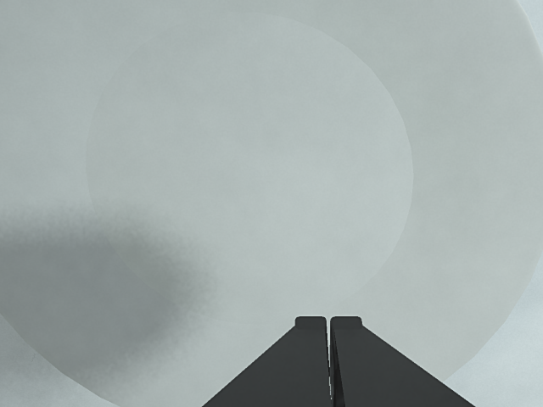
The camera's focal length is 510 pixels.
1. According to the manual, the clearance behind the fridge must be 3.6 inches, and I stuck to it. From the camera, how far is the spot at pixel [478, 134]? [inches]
8.1
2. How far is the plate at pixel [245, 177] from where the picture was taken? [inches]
9.2
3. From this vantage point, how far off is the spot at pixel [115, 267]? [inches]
10
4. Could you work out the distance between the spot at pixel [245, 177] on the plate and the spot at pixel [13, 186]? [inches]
4.1
